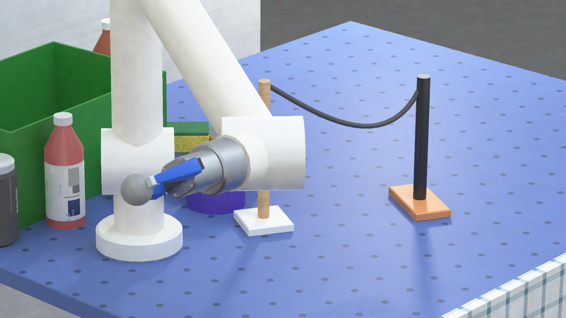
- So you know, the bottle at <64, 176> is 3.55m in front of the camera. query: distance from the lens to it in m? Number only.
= 3.55
